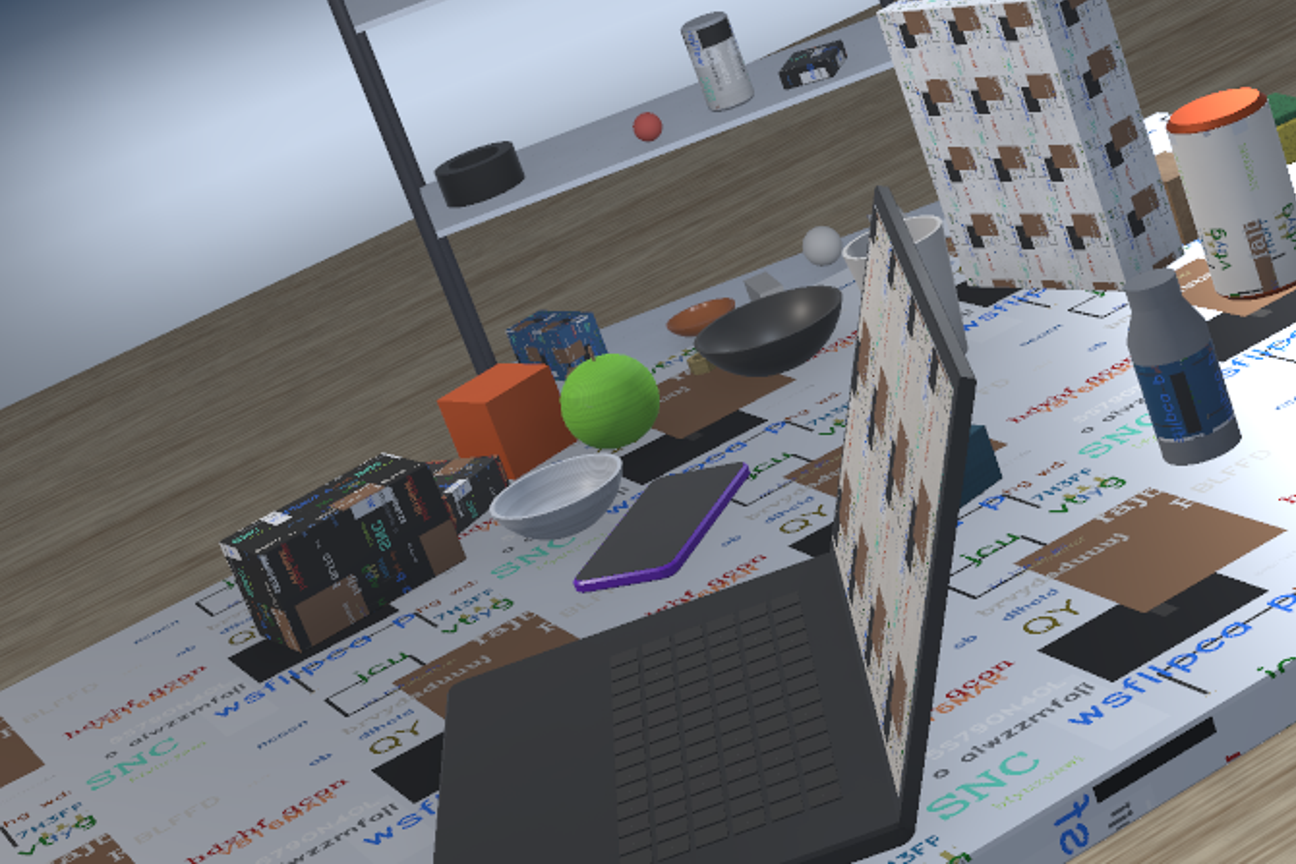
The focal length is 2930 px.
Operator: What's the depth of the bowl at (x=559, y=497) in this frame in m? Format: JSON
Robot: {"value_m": 1.92}
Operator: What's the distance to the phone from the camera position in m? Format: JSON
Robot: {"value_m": 1.81}
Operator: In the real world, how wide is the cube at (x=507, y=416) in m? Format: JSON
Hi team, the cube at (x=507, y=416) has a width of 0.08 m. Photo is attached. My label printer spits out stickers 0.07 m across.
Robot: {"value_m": 0.08}
